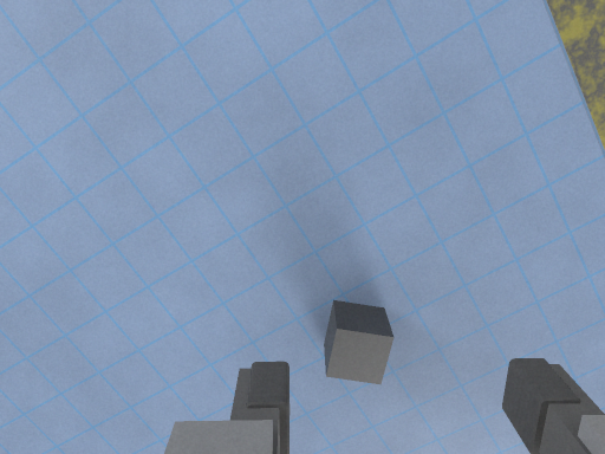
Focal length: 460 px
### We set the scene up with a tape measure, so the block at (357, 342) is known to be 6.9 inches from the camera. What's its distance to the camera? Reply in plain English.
I'll go with the given 6.9 inches.

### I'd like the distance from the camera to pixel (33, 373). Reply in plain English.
That's 8.2 inches.

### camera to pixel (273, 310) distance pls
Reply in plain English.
That's 7.7 inches.

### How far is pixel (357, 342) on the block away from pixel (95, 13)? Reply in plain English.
It comes to 5.9 inches.

